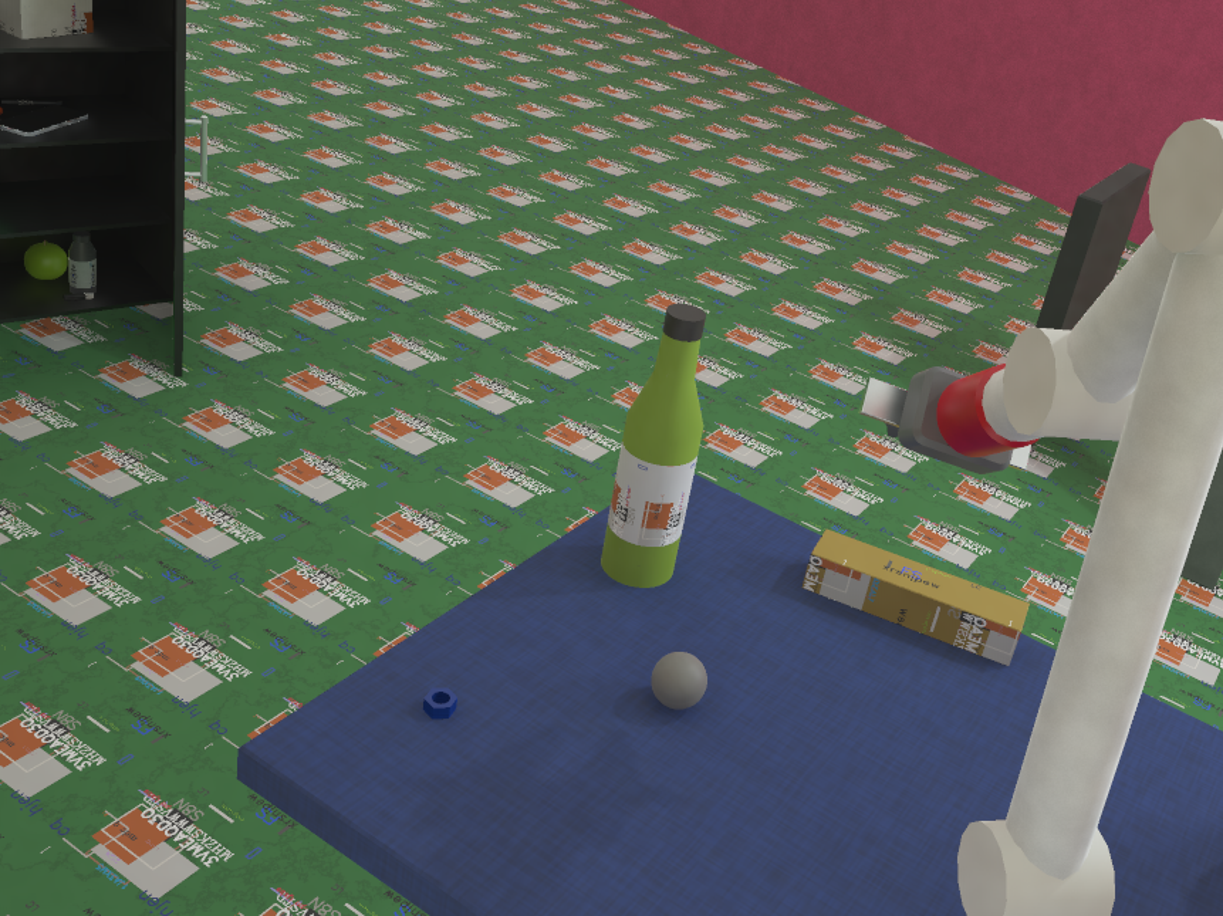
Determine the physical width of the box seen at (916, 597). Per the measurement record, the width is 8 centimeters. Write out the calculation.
True span = 8.0 cm (as stated)
No estimate is needed, so the answer is 8.0 cm.
